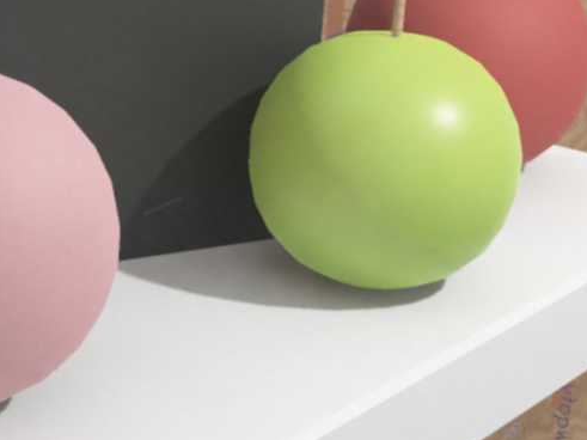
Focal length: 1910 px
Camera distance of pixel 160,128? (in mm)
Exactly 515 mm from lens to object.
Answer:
515 mm.
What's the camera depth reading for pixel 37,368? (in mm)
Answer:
404 mm.
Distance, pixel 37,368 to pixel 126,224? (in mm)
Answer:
119 mm.
